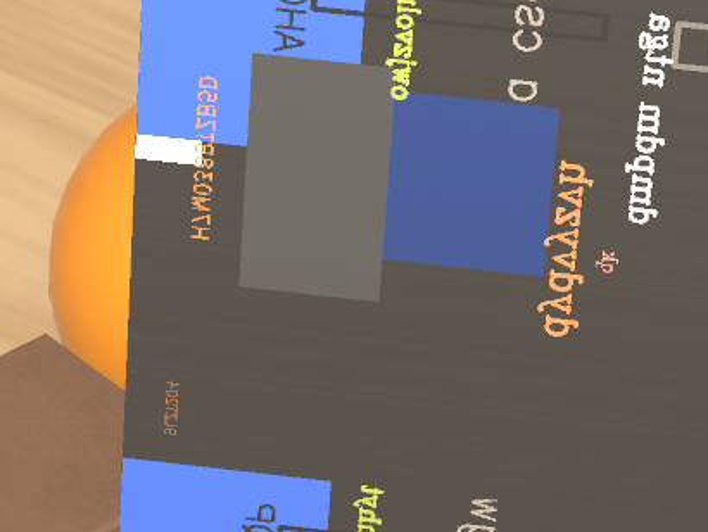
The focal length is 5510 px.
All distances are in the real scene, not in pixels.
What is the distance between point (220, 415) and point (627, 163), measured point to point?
64mm.
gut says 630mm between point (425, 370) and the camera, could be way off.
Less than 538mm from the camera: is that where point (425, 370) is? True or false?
False.
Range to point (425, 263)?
661mm.
